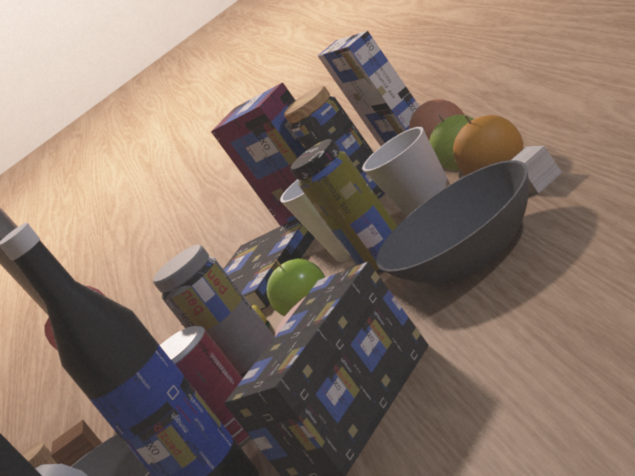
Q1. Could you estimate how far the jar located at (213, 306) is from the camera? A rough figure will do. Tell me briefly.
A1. I'd estimate 137cm.

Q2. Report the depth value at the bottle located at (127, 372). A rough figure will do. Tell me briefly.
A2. That's 116cm.

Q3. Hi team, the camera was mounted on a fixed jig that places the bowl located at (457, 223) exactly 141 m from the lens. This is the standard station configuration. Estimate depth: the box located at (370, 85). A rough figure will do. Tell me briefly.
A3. Around 170cm.

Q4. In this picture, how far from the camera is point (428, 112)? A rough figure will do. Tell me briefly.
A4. It's 165cm away.

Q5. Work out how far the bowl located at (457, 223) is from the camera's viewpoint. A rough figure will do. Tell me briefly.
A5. I think there's been a mix-up: it looks like 141cm, not 141 m.

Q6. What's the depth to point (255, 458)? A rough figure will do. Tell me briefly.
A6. I'd estimate 127cm.

